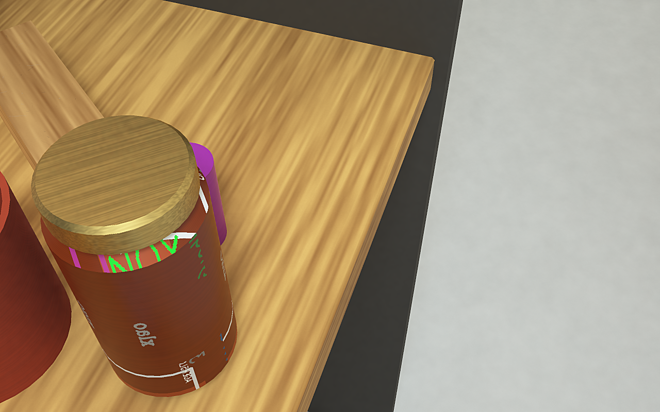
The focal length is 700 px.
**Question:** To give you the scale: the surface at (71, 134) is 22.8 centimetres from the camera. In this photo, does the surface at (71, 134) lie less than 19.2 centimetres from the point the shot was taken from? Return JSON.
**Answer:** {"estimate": false}

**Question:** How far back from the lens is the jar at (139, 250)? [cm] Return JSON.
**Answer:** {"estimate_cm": 21.6}

